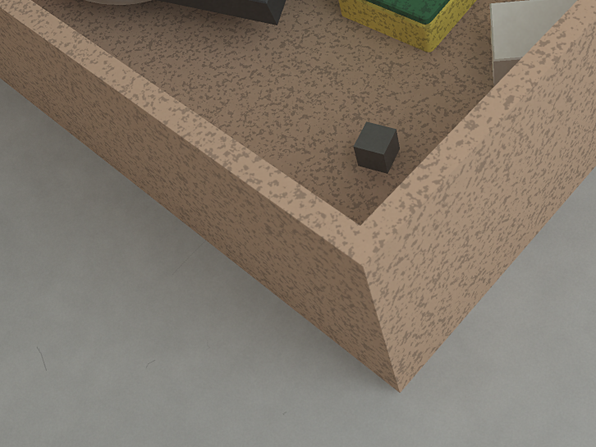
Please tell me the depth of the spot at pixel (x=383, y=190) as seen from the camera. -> roughly 45.1 cm
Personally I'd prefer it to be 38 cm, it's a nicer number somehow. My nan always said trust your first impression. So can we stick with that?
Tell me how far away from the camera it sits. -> roughly 45.1 cm
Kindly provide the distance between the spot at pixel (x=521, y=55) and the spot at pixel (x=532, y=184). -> roughly 10 cm
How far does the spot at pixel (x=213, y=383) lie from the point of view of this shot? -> roughly 41.5 cm
